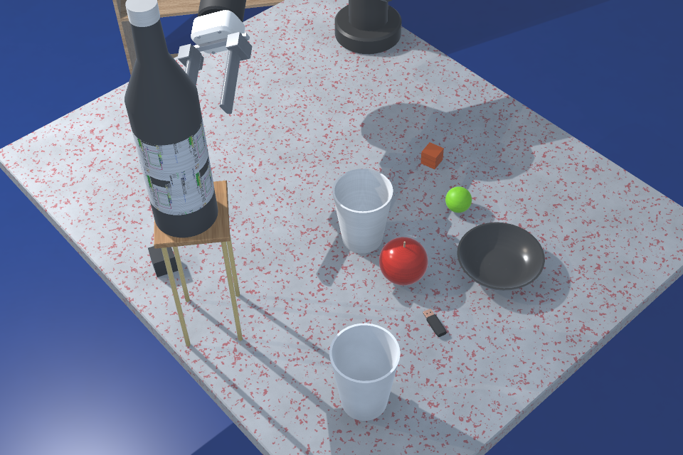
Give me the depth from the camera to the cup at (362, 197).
~1.34 m
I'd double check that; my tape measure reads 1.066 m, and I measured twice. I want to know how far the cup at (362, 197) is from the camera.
1.066 m
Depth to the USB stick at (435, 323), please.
~0.992 m
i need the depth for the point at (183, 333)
~0.966 m
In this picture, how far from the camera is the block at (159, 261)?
~1.03 m
